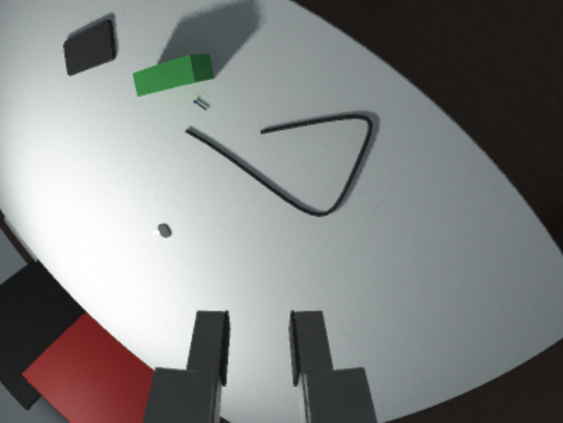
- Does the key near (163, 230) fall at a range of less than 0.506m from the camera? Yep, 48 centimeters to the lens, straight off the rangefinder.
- yes
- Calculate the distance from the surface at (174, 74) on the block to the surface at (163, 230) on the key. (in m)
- 0.27m
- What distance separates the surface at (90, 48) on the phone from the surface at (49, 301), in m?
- 1.868m
